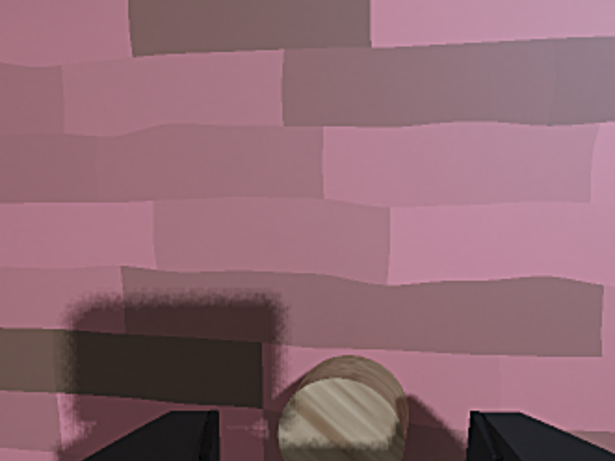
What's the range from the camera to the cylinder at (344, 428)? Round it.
17 cm.

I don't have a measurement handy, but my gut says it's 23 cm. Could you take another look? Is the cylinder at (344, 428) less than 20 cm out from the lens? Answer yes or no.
Yes.

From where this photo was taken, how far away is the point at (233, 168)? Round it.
19 cm.

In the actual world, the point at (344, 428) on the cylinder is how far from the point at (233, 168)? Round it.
8 cm.

